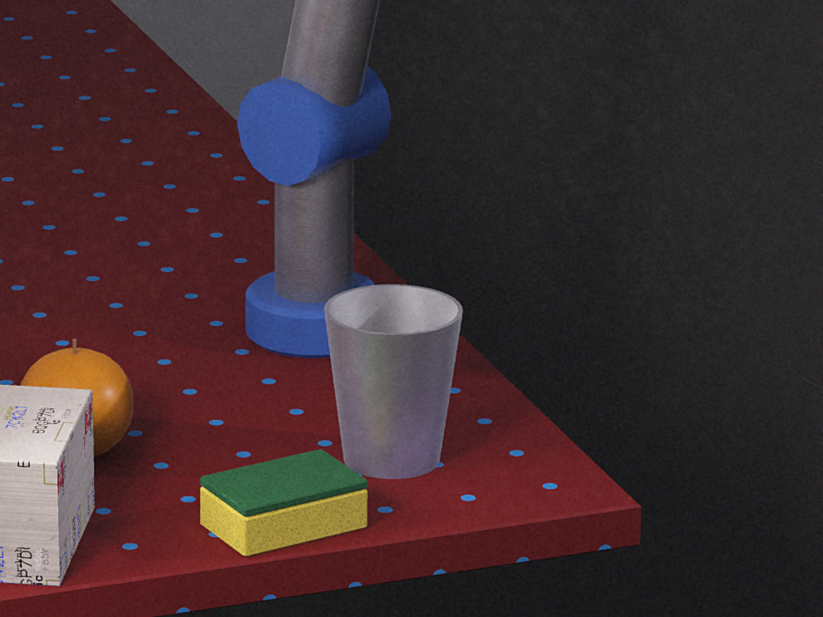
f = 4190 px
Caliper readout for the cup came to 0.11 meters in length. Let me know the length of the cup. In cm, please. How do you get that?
Actual size = 11.0 cm (from the question)
Answer: 11.0 cm
